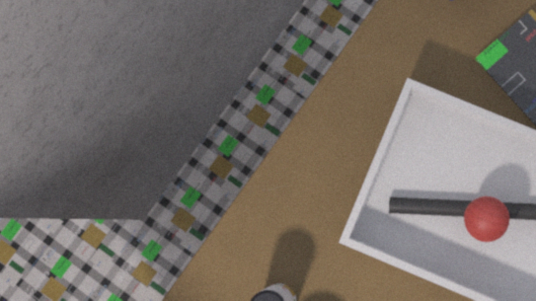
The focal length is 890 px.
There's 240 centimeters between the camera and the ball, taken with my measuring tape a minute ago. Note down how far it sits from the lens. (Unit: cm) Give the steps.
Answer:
Distance from the camera = 240.0 cm (your figure)
No estimate is needed, so the answer is 240.0 cm.
